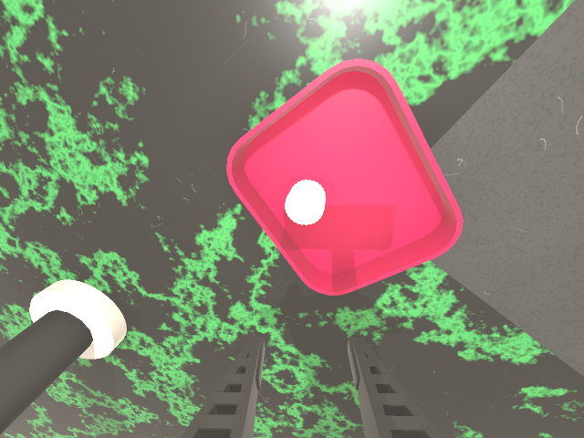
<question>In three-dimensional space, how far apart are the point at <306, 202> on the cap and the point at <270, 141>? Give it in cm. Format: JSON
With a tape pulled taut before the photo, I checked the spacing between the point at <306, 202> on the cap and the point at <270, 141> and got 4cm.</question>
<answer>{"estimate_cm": 4}</answer>
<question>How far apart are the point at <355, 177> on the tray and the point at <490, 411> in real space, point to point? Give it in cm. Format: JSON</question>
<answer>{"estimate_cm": 22.5}</answer>
